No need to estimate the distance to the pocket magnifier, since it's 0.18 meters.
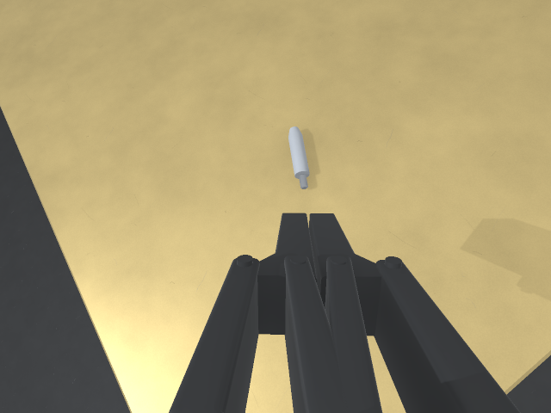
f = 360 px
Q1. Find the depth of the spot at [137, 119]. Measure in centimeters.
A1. ~33cm

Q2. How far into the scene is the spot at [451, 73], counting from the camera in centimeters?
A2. ~28.3cm

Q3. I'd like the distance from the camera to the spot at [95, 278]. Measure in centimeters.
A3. ~27.1cm

